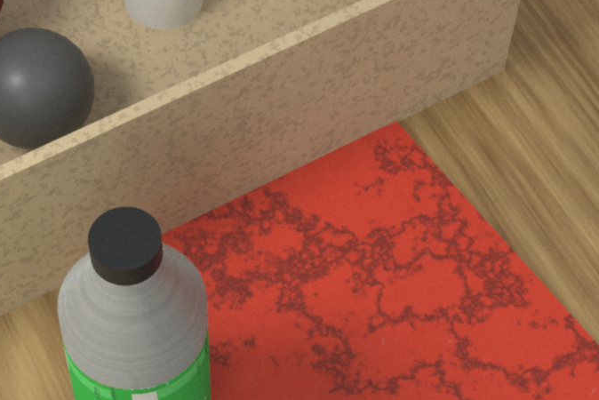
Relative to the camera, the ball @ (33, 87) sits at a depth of 0.837 metres.
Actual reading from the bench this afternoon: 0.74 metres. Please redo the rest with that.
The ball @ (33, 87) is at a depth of 0.74 metres.
